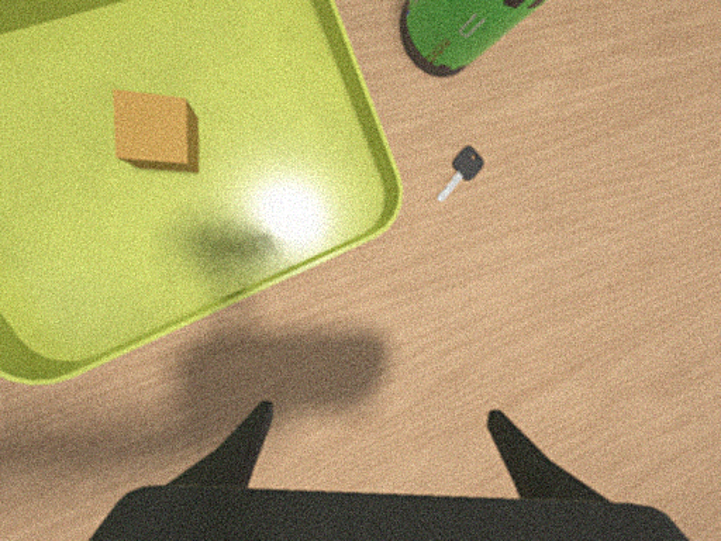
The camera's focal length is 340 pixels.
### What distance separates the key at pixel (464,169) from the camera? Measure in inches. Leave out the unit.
11.2

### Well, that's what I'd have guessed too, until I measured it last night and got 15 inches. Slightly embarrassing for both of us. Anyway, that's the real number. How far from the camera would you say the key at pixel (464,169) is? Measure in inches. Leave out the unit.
15

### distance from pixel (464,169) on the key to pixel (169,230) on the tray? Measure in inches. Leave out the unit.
12.1

